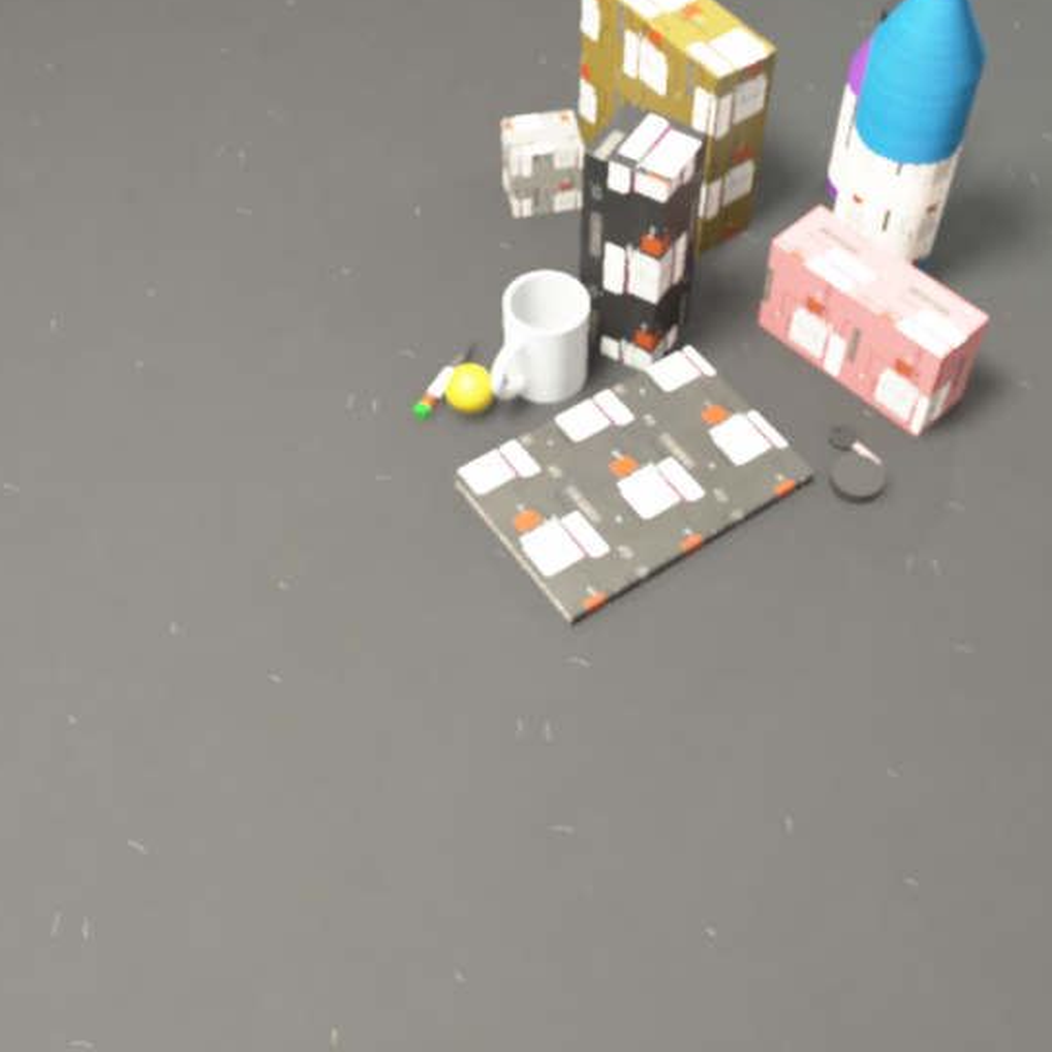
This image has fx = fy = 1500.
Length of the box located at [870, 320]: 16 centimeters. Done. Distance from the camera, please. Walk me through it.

Physical size = 16.0 cm (from the question)
Edge pixels: (771, 255), (964, 384)
Size in the image = sqrt((964 - 771)**2 + (384 - 255)**2) = 232 px
Depth = focal length * physical size / size in the image = 1500 * 16.0 / 232 = 103.4 cm
